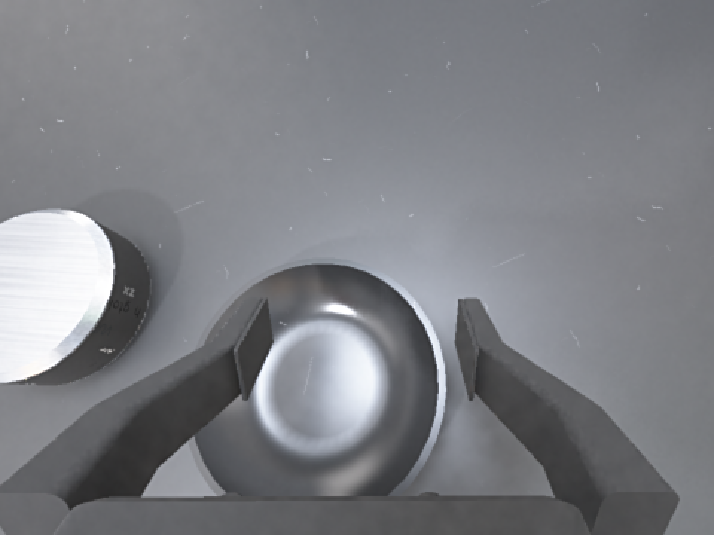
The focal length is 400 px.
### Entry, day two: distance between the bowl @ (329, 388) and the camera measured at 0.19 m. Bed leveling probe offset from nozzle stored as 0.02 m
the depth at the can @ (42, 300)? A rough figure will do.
Along the camera's viewing axis, the can @ (42, 300) is 0.19 m out.

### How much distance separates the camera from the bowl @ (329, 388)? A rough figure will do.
The bowl @ (329, 388) sits 0.19 m from the camera.

